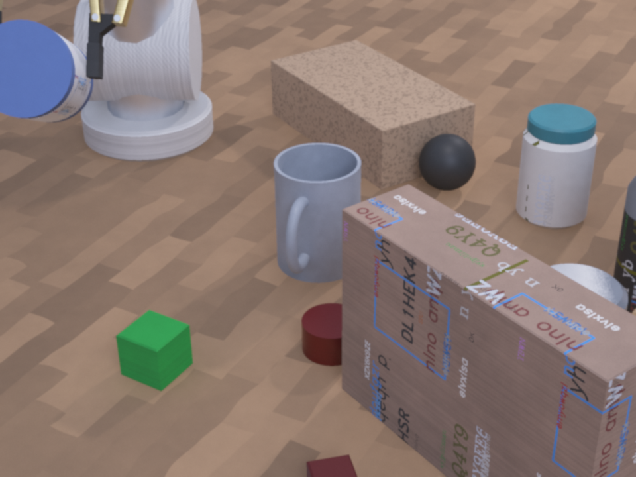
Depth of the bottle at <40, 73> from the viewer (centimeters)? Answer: ~67.4cm
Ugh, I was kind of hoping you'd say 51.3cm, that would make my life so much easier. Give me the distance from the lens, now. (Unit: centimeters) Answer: ~67.4cm
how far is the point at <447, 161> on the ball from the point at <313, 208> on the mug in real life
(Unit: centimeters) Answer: ~19.7cm
